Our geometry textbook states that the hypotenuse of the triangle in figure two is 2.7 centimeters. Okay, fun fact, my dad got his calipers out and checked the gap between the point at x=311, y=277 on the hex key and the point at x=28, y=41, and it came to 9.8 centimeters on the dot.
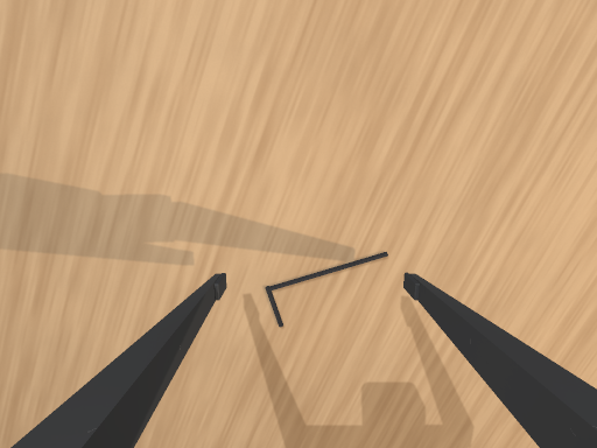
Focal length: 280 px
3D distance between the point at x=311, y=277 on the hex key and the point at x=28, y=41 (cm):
9.8
